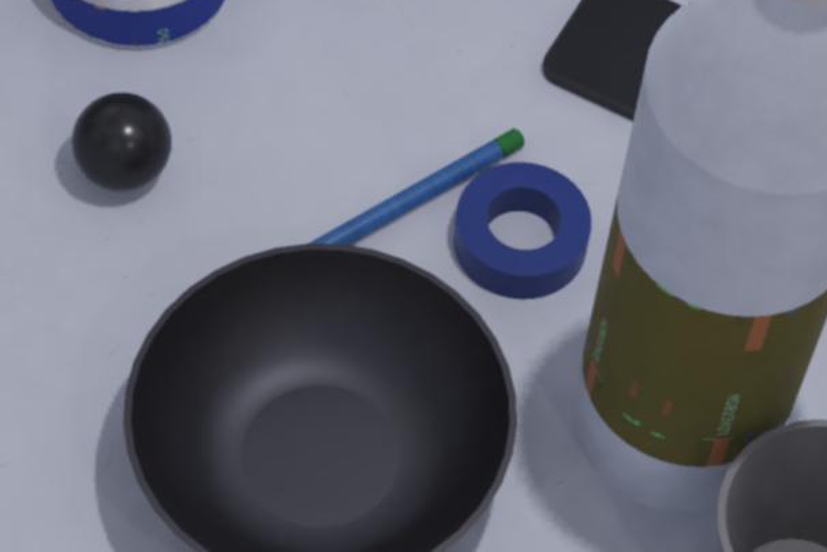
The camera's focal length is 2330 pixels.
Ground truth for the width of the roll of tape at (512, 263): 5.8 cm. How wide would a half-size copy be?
2.9 cm.
